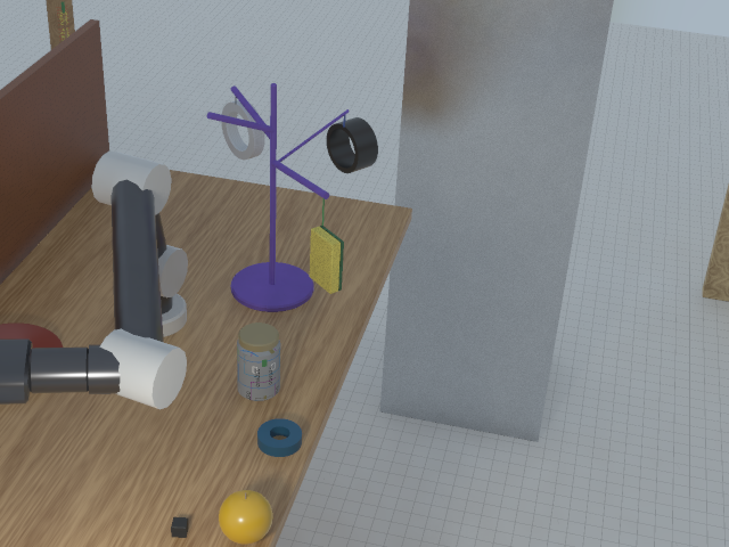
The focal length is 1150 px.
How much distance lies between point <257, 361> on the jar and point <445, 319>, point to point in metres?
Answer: 1.13
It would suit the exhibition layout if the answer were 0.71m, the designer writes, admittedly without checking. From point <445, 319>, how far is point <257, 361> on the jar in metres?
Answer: 1.13
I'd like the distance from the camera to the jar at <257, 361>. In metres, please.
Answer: 1.87
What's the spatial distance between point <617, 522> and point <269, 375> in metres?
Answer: 1.3
